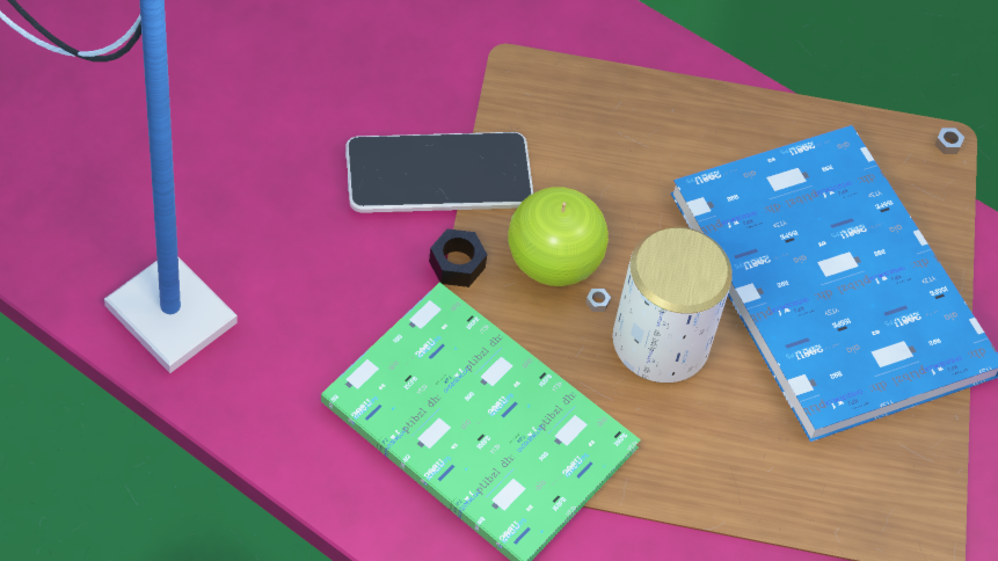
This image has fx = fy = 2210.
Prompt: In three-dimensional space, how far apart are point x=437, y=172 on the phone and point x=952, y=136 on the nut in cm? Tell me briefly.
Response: Close to 43 centimetres.

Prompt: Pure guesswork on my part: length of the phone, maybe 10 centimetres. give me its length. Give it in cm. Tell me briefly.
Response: Maybe 15 centimetres.

